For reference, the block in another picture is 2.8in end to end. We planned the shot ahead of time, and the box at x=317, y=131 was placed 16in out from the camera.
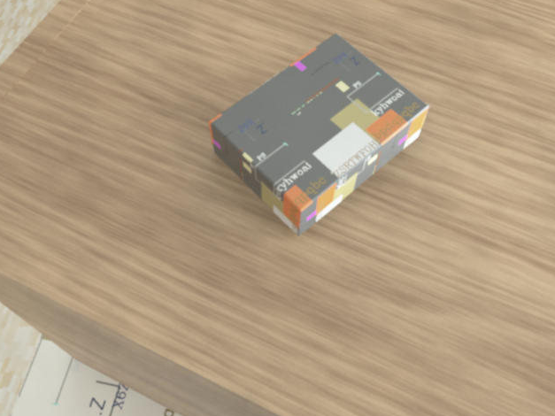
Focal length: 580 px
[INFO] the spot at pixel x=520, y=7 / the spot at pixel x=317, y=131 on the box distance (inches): 10.1
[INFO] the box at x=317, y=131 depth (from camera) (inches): 16
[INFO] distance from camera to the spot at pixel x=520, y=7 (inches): 20.4
